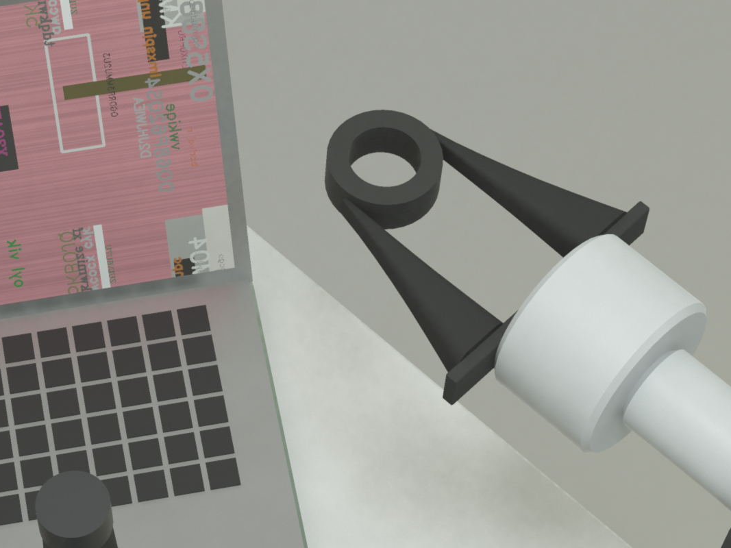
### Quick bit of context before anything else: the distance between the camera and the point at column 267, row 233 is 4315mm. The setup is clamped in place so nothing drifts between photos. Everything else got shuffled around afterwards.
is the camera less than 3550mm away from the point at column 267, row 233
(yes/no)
No

